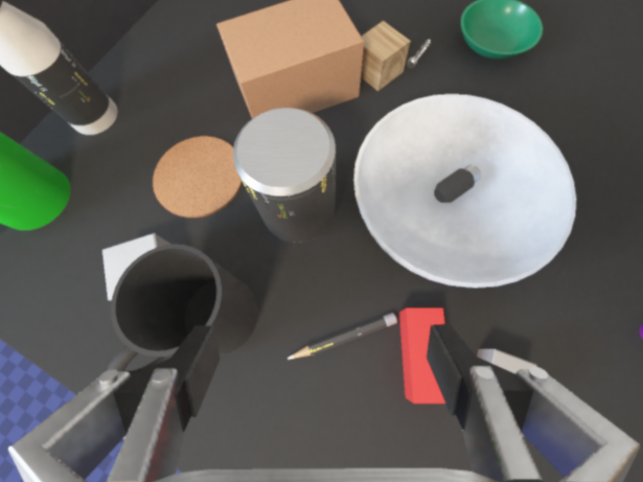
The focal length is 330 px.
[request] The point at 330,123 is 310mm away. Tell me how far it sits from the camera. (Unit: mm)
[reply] 310
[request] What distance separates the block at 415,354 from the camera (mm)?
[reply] 218
